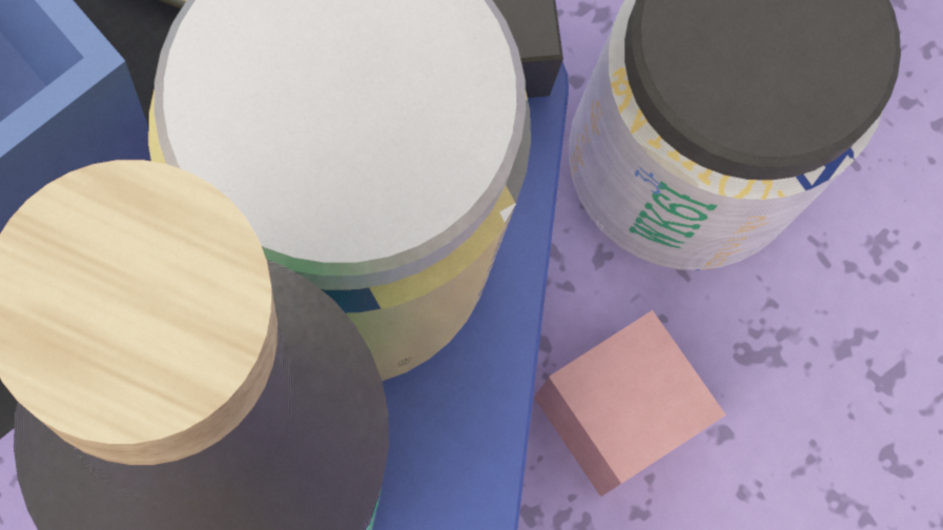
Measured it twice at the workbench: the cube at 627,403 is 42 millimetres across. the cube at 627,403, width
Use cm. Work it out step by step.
Physical span ≈ 4.2 cm (from the question)
Answer: 4.2 cm
